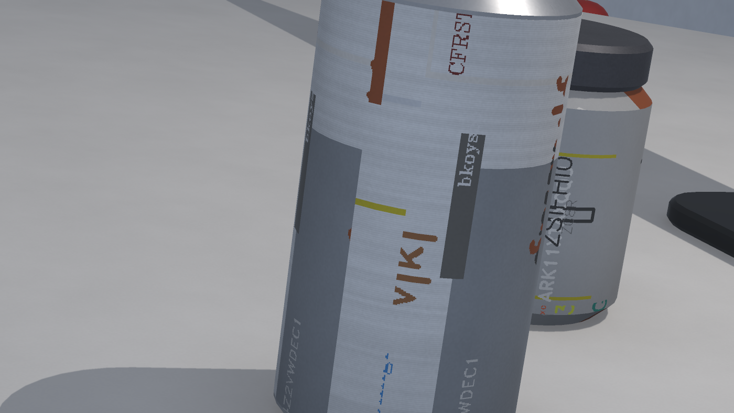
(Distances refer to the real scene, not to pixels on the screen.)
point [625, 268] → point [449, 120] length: 0.241 m
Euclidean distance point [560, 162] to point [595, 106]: 0.021 m
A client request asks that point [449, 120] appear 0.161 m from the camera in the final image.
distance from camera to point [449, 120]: 0.374 m
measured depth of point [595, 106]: 0.498 m
